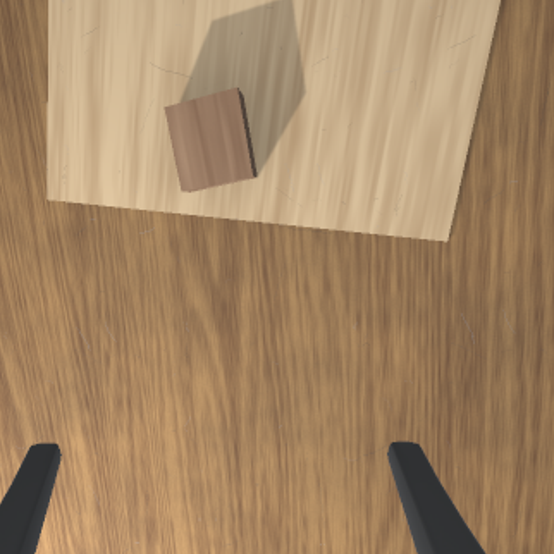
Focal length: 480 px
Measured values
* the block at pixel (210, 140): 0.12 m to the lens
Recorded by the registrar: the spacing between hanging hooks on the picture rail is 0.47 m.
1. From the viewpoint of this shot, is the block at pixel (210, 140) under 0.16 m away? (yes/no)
Yes.
